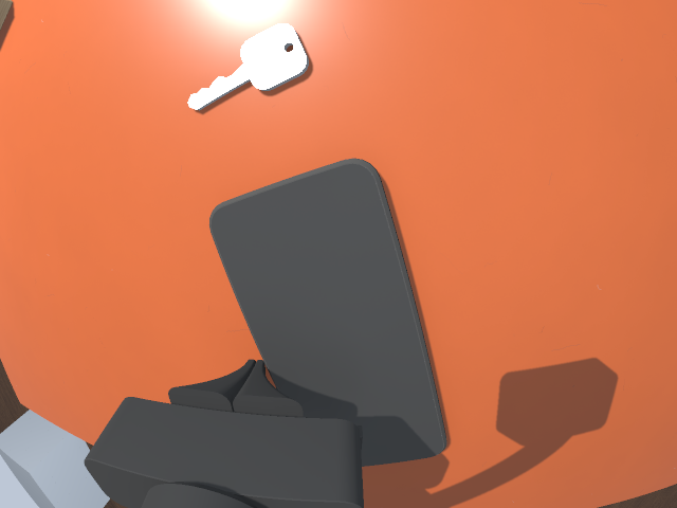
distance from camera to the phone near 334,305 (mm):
143
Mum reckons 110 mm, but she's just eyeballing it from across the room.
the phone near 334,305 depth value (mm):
143
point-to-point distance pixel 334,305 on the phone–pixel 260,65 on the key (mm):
104
